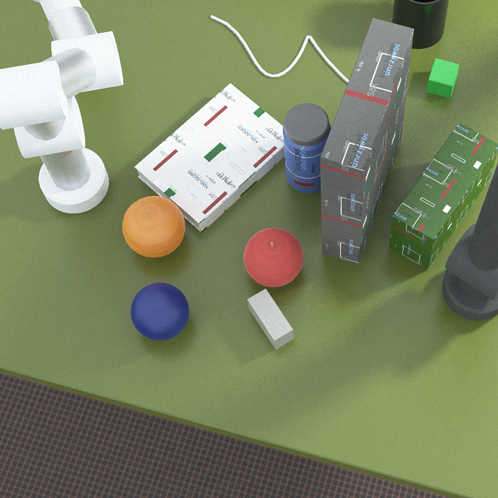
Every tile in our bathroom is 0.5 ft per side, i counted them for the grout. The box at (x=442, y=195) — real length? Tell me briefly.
Looks like 0.6 ft.

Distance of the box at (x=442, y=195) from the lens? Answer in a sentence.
It's 4.5 ft away.

